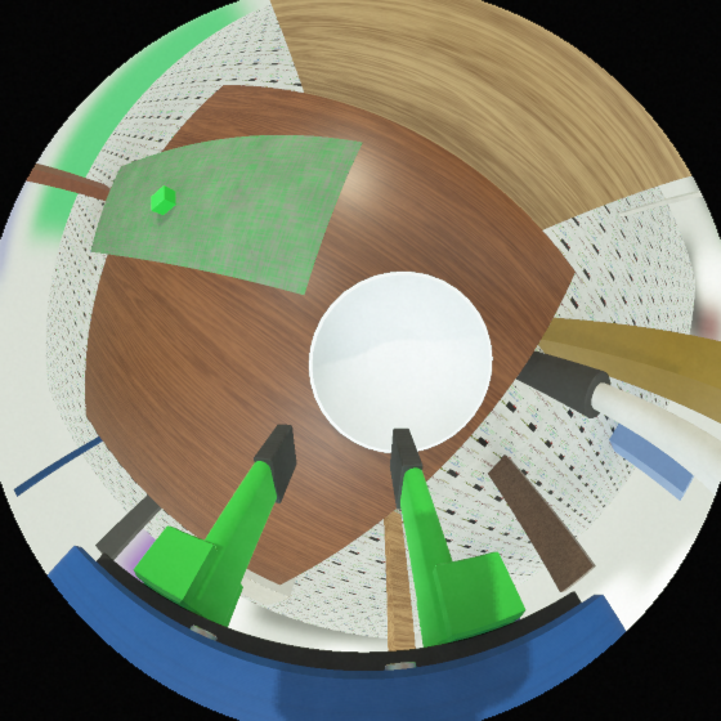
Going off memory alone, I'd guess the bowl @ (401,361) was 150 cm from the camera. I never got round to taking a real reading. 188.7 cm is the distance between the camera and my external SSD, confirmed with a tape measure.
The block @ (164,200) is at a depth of 22.3 cm.
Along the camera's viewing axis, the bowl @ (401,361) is 28.6 cm out.
